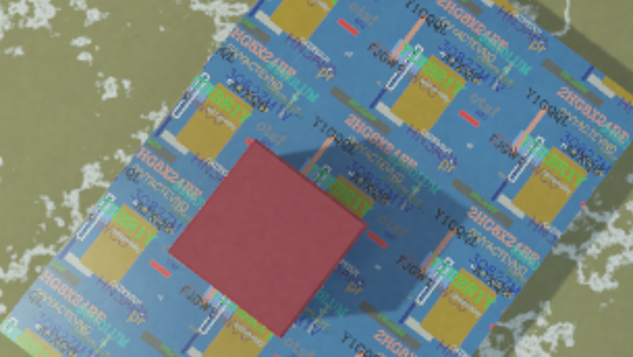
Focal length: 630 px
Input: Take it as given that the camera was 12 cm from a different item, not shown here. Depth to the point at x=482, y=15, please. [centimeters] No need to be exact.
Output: Approximately 27 cm
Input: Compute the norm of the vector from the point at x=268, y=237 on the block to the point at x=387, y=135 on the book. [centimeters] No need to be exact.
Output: Approximately 8 cm
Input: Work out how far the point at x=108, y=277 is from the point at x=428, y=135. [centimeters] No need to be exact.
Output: Approximately 15 cm
